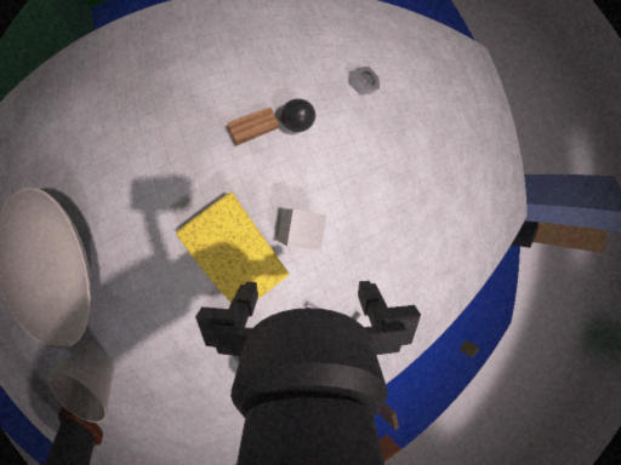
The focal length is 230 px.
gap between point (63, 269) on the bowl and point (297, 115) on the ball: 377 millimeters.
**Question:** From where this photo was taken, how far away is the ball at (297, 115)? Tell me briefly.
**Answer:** 248 millimeters from the camera.

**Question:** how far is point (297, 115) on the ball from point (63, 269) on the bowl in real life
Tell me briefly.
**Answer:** According to the information above, 377 millimeters.

